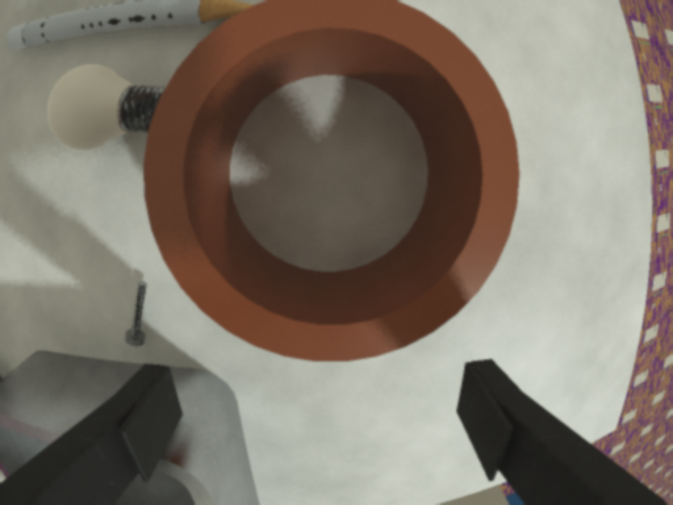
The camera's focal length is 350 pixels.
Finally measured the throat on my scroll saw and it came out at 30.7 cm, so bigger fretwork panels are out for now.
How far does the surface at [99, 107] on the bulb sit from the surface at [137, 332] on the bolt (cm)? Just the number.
9.4
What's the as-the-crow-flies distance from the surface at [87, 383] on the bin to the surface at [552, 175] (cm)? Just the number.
22.8
